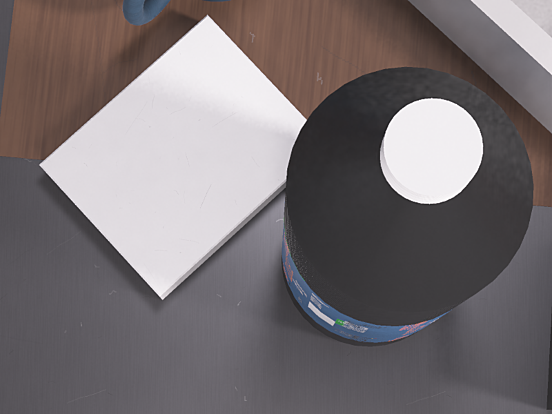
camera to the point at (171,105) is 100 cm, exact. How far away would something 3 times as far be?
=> 300 cm
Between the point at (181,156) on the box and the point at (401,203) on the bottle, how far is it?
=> 38.2 cm
